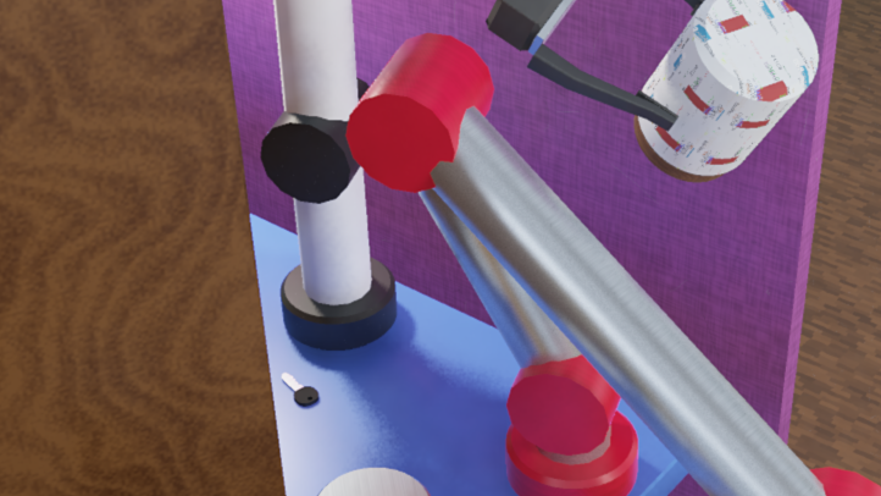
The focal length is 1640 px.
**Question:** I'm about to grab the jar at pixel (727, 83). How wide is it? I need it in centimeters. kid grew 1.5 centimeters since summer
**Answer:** 8.5 centimeters

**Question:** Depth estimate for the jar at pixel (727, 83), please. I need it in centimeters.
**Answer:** 104.8 centimeters

